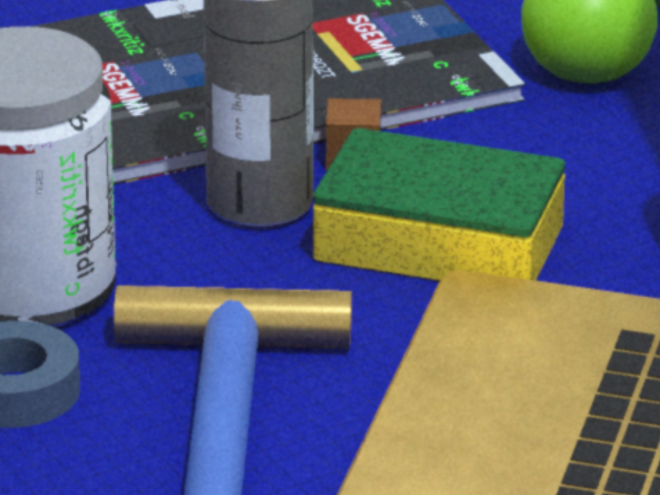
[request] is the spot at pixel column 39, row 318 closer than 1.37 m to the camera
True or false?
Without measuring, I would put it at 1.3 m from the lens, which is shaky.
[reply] false
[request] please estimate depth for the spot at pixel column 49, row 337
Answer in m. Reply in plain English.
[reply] Close to 1.74 m.
